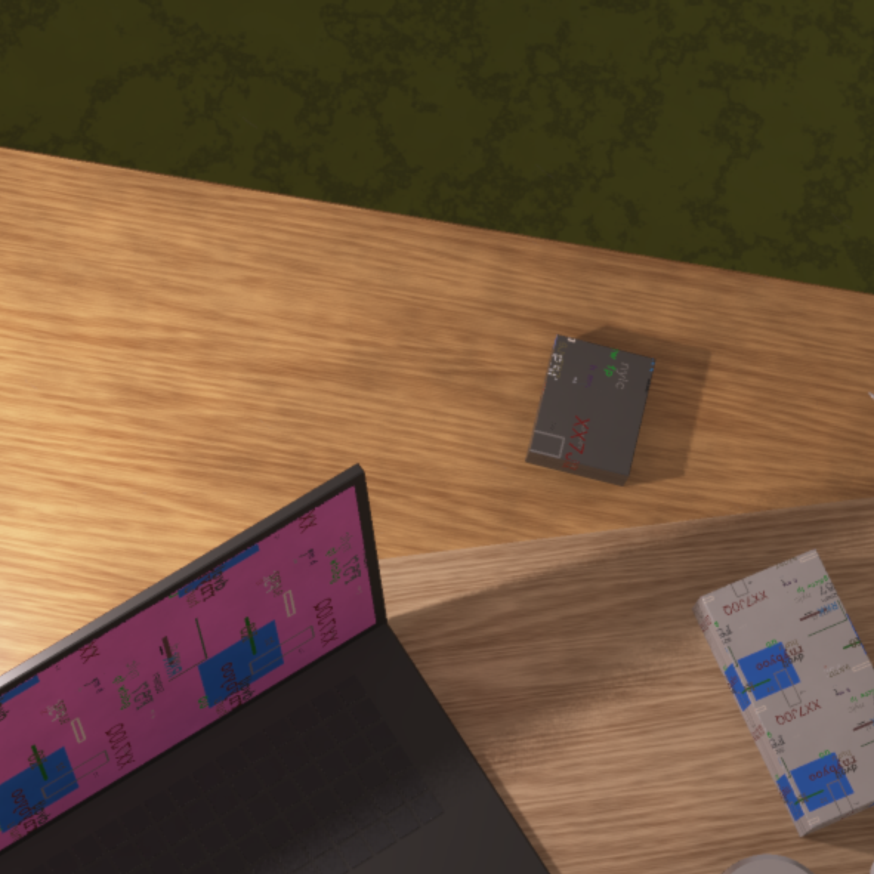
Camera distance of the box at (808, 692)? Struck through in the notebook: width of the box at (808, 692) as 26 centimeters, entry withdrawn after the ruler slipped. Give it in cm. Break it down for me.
True size ~ 9.5 cm
Endpoints: (745, 721), (870, 662)
Size in the image = sqrt((870 - 745)**2 + (721 - 662)**2) = 138 px
Focal length ~ 3270 px
Depth = focal length * true size / size in the image = 3270 * 9.5 / 138 = 225.1 cm
